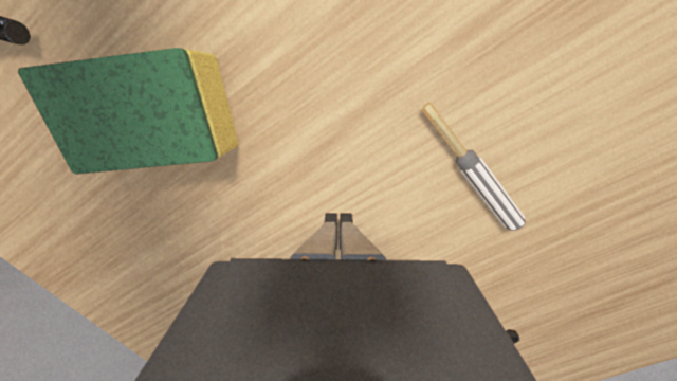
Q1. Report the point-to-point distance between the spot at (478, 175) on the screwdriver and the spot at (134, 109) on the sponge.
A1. ~21.9 centimeters.

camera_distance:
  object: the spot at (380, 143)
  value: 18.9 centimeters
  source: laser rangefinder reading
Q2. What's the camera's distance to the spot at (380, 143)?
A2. 18.9 centimeters.

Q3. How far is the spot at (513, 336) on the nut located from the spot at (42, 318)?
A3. ~69.9 centimeters.

